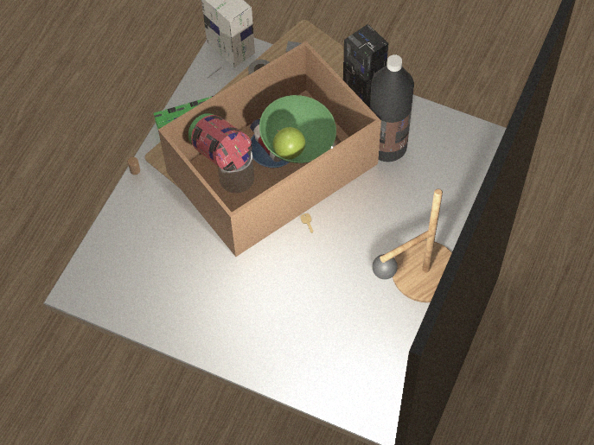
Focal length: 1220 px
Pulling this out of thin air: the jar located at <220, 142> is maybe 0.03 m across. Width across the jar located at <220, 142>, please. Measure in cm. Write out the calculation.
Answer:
Depth ≈ 247.8 cm
Opposite edges: (208, 158), (231, 124)
Size in pixels = √((231 − 208)² + (158 − 124)²) = 41 px
Actual size = depth × size in pixels ÷ focal length = 247.8 × 41 ÷ 1220 = 8.3 cm
